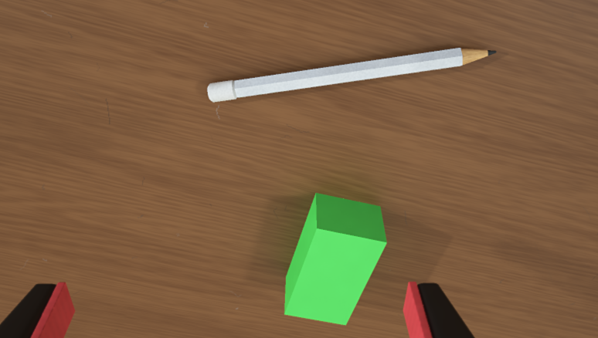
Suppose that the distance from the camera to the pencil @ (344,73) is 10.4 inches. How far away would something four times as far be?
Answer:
It works out to 41.6 inches.
